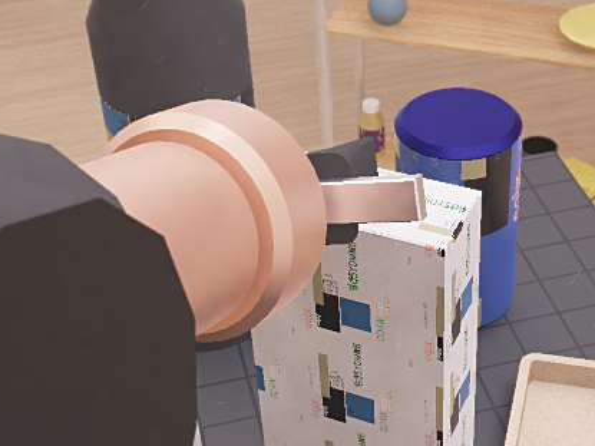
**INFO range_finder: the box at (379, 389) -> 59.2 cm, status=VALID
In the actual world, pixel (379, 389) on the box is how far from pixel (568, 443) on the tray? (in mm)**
196mm

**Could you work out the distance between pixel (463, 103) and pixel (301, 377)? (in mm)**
247mm

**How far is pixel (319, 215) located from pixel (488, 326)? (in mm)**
444mm

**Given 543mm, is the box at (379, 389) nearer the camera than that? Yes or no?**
No

